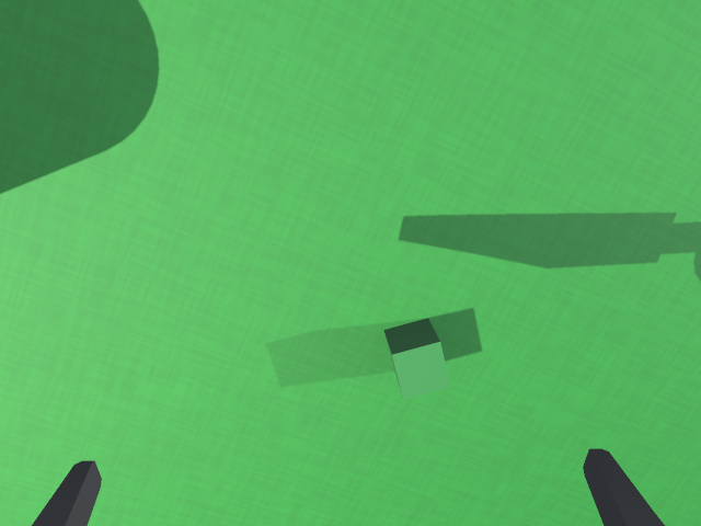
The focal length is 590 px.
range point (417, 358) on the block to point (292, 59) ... 11 cm
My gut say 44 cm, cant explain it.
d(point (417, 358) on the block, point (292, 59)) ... 11 cm
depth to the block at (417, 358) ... 21 cm
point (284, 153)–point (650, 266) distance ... 15 cm
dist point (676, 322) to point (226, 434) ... 19 cm
